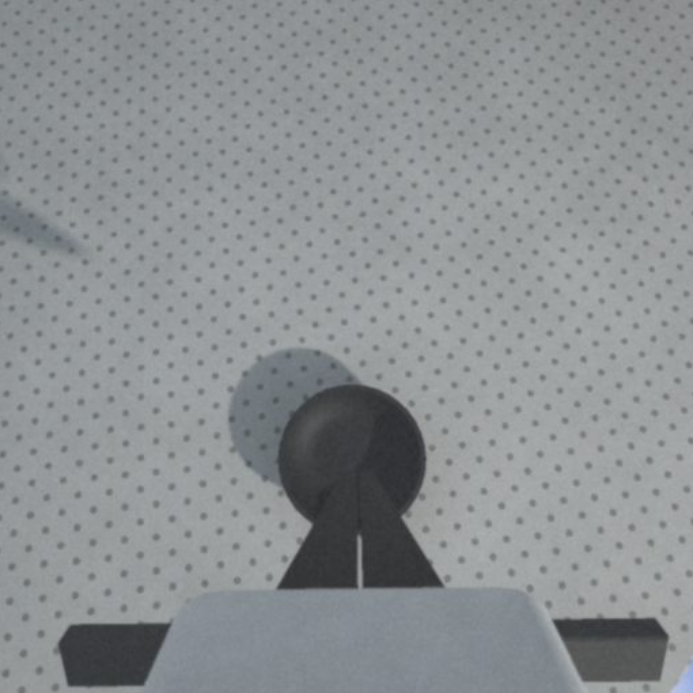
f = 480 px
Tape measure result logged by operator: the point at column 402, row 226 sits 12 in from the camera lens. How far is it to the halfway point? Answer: 6 in
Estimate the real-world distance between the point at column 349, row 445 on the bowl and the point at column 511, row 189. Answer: 7.5 in
